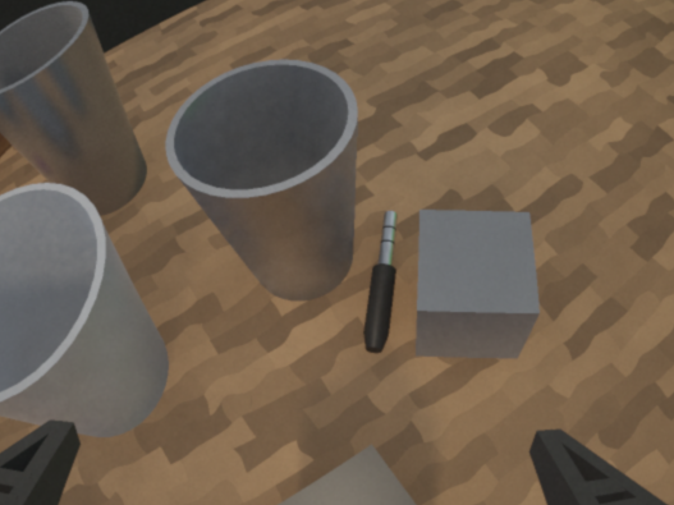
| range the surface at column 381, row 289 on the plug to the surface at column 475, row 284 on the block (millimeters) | 49 |
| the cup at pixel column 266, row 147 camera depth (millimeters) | 218 |
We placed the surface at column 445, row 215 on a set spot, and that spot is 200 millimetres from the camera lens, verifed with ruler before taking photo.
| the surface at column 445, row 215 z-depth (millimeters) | 200 |
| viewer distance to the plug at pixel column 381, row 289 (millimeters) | 223 |
